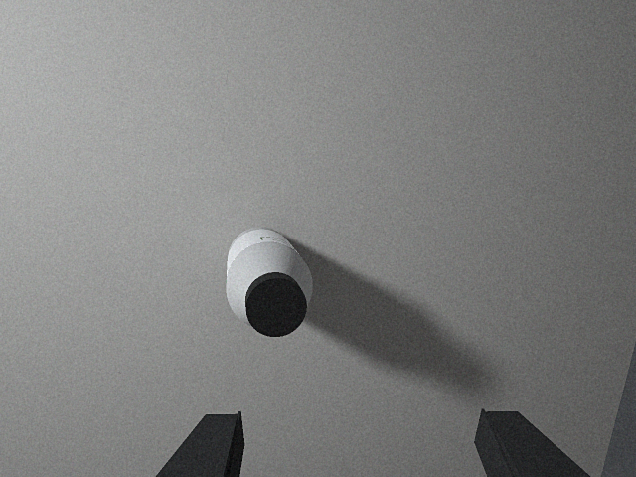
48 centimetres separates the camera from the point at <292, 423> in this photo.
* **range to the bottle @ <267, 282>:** 28 centimetres.
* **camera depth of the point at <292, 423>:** 48 centimetres.
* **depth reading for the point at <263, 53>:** 42 centimetres.
